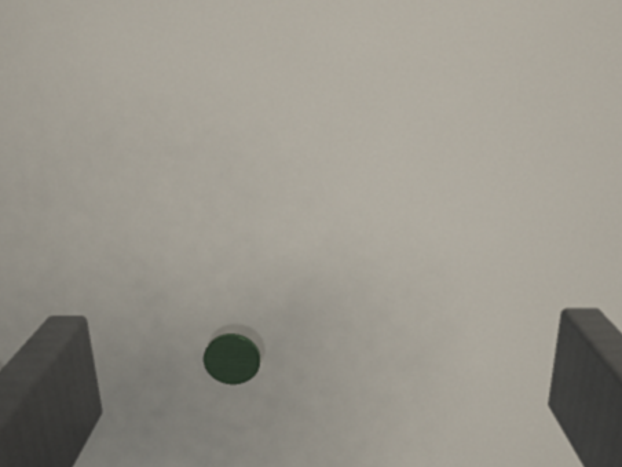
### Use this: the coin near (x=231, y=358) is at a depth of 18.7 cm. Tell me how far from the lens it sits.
18.7 cm.

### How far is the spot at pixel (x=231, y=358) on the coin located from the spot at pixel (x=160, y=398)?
Approximately 3.2 cm.

